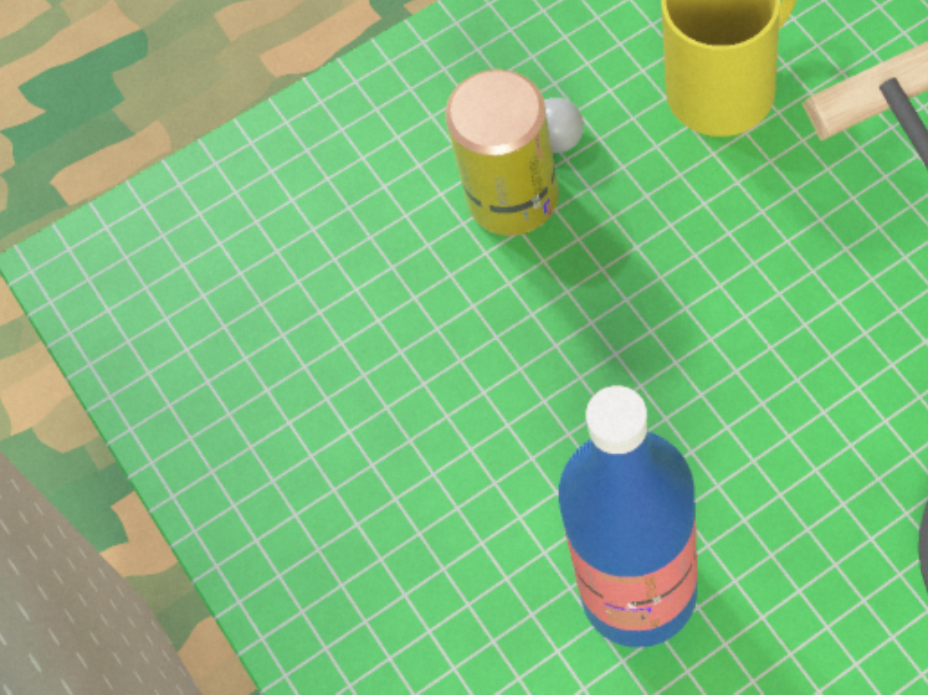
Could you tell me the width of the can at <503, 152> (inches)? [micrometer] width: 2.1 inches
2.1 inches
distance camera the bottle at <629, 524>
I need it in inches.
About 33.2 inches
